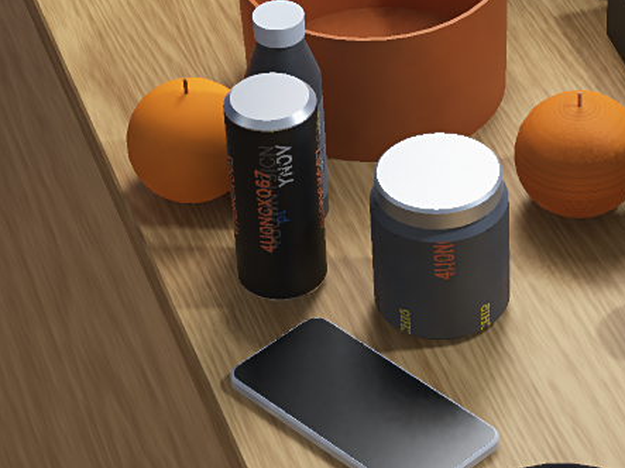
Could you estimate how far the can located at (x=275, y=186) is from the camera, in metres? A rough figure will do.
1.7

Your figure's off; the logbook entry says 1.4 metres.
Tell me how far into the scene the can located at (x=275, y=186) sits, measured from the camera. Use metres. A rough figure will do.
1.4

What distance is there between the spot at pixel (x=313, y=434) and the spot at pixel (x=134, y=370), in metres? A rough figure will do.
1.1

